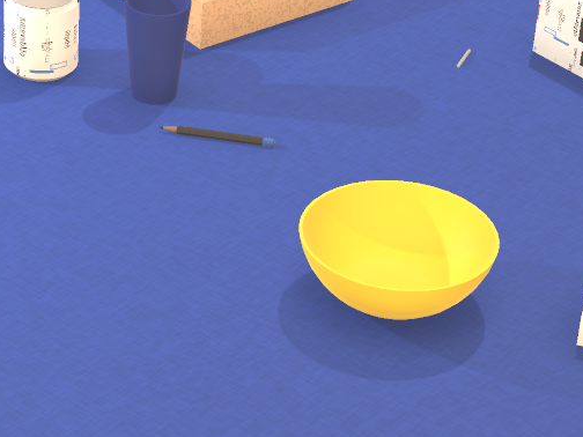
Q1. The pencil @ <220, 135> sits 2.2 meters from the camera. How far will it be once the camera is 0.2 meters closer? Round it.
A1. 2 meters.

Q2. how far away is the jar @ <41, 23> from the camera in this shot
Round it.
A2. Approx. 2.2 meters.

